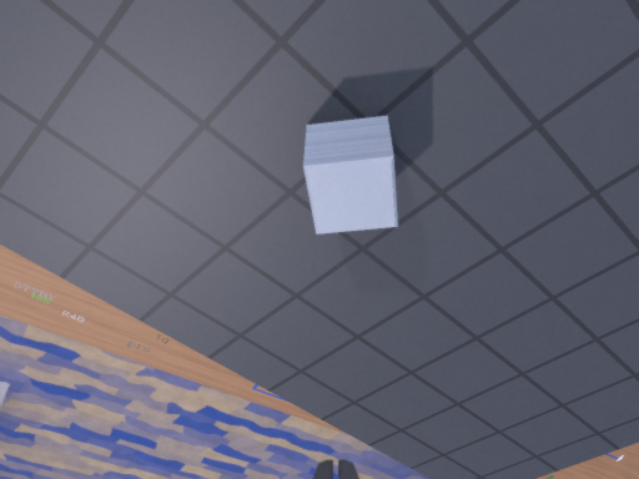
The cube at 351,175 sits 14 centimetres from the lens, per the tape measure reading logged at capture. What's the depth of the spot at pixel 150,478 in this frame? approx. 164.6 centimetres
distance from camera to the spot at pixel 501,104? approx. 15.1 centimetres
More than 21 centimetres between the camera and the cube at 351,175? no
